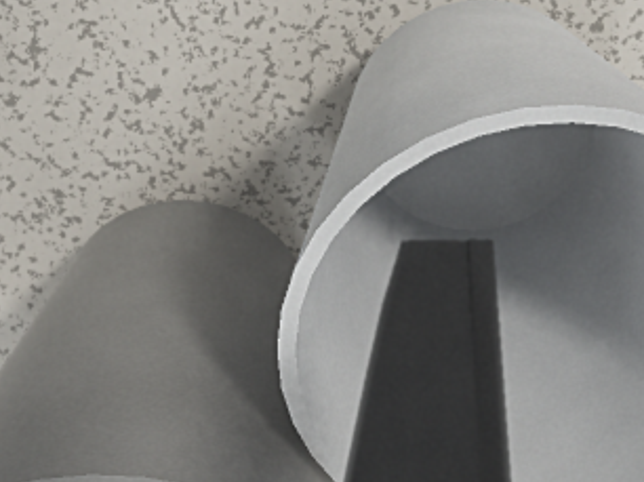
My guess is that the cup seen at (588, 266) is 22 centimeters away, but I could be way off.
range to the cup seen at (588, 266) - 25.3 centimeters
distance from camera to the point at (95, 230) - 28.4 centimeters
